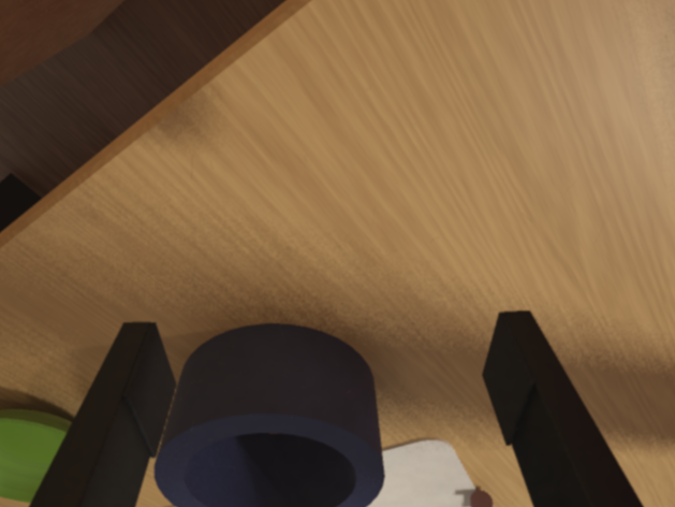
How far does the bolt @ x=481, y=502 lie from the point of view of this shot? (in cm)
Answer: 30.7 centimetres.
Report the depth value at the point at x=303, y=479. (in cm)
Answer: 24.9 centimetres.
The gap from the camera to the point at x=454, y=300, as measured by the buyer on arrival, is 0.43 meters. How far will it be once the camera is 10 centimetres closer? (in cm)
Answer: 33 centimetres.
